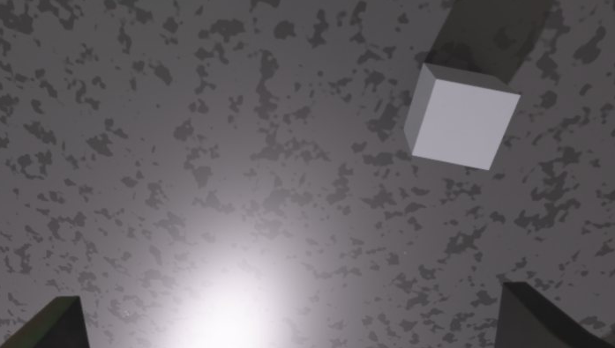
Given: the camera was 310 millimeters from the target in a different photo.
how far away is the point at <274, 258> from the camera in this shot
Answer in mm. approximately 237 millimeters
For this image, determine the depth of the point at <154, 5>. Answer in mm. approximately 182 millimeters
